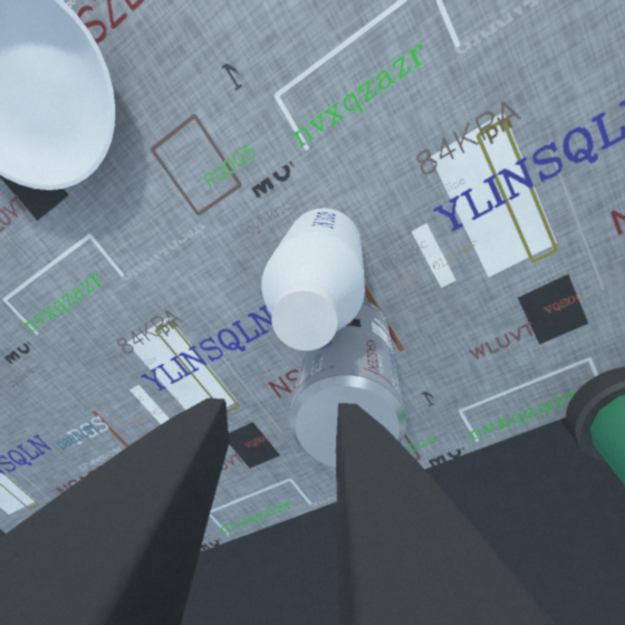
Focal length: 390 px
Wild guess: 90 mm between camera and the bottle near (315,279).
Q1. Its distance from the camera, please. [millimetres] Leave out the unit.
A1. 189

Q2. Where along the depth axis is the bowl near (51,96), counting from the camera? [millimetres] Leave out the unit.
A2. 273

